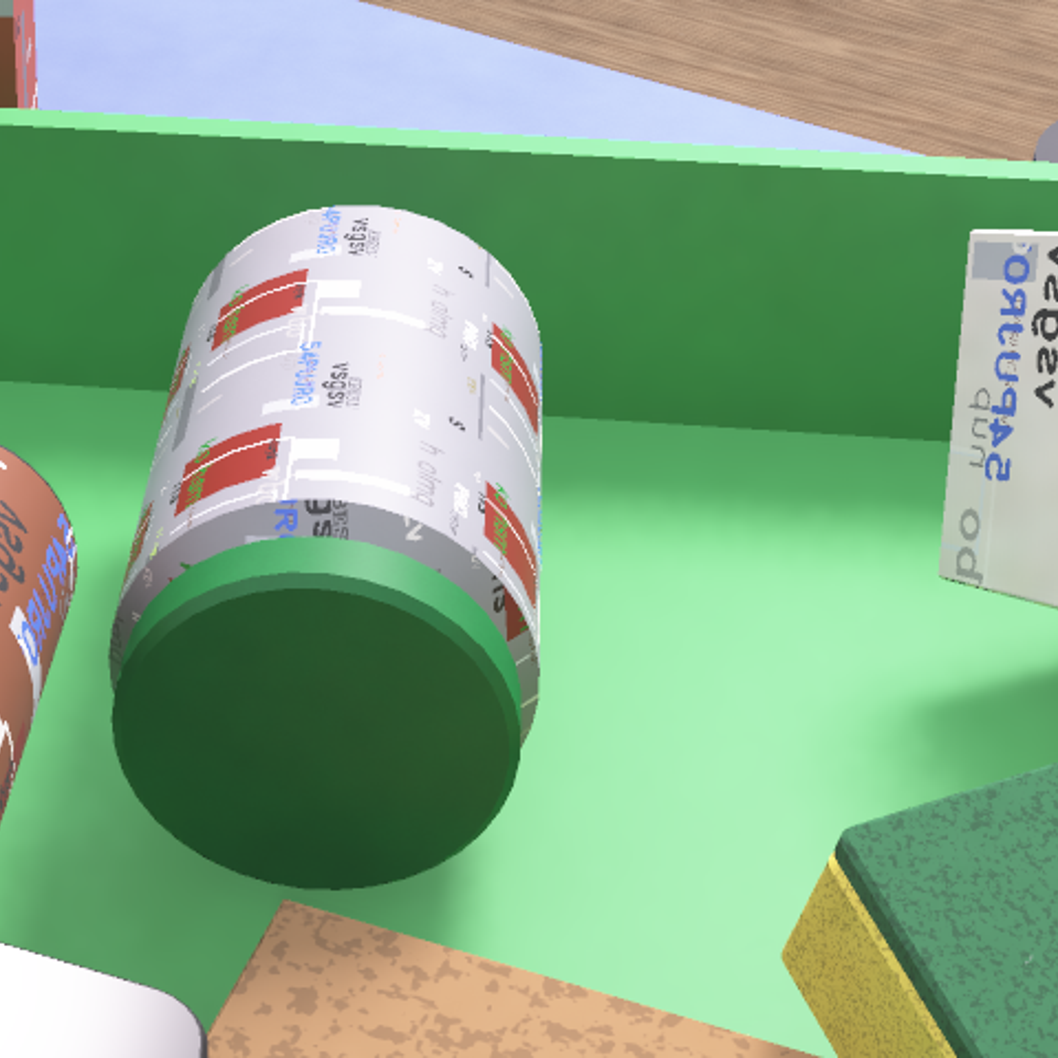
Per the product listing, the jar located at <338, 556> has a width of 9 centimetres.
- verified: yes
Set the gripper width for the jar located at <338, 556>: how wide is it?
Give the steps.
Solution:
Physical span ~ 9.0 cm (your figure)
Answer: 9.0 cm
